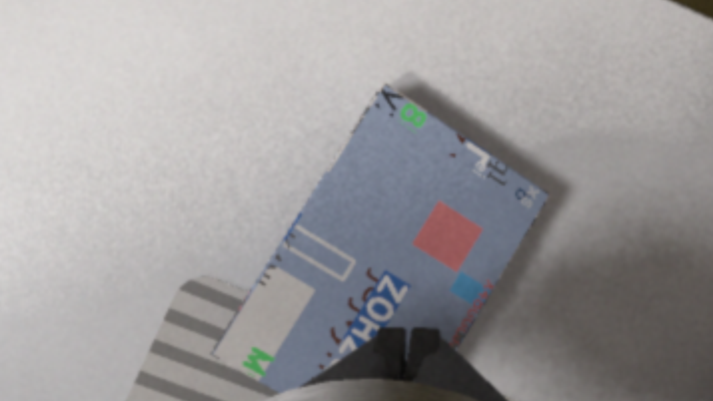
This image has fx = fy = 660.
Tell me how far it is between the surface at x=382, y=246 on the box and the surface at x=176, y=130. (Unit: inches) Around 3 in, point to point.
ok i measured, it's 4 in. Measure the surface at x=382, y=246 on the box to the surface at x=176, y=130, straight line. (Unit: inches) Straight line: 4 in.
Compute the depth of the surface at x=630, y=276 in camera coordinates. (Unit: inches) 12 in from the camera.
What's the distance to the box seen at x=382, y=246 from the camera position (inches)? Depth: 11 in.
